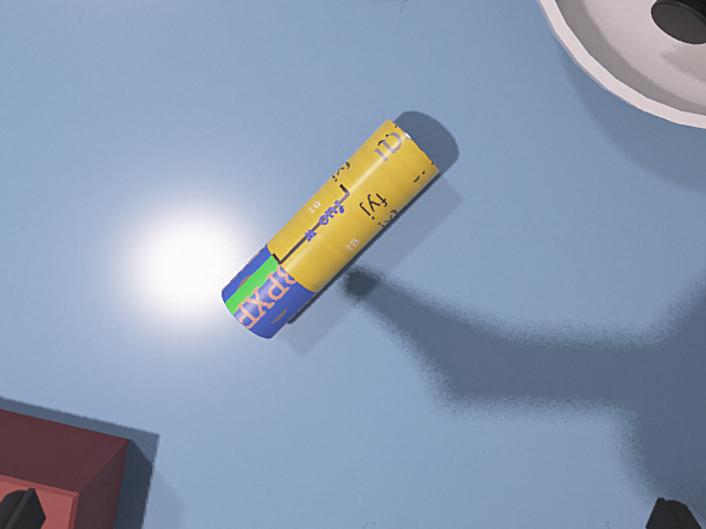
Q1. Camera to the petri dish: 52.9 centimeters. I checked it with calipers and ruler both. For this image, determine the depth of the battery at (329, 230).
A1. 16 centimeters

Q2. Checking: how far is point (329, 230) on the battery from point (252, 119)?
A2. 4.5 centimeters

